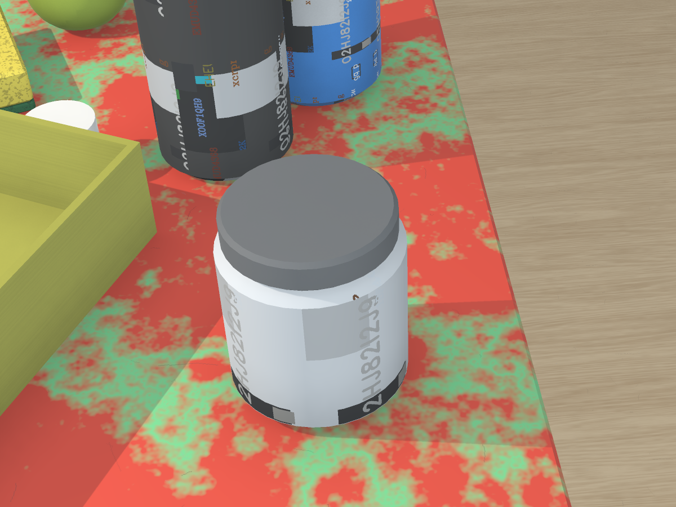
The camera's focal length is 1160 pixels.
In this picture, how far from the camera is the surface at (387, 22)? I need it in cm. 78.1 centimeters
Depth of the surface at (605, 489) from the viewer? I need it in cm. 133.4 centimeters
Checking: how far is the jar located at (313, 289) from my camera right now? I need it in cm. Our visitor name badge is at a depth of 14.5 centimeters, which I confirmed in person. 45.7 centimeters
